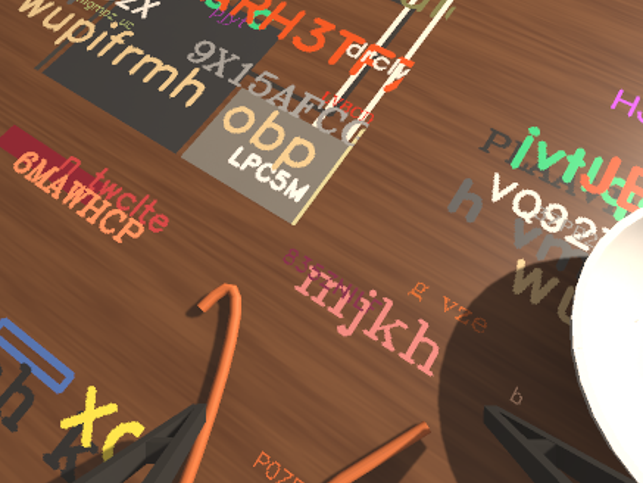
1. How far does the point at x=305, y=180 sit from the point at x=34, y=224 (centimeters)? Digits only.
12
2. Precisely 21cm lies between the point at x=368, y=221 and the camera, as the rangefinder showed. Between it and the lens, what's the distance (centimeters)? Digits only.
21
